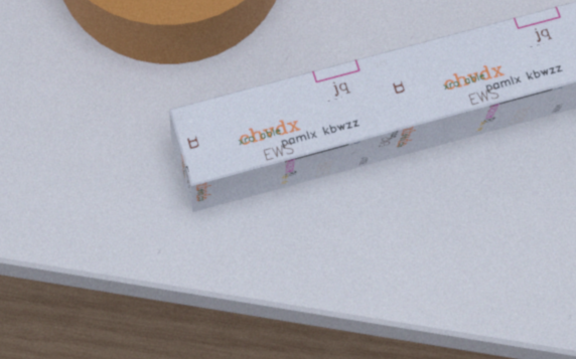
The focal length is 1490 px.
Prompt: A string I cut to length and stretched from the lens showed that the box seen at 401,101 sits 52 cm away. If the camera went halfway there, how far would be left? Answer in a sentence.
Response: That would be 26 cm.

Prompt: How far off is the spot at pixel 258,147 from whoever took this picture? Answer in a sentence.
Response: The camera is separated from the spot at pixel 258,147 by 51.2 cm.

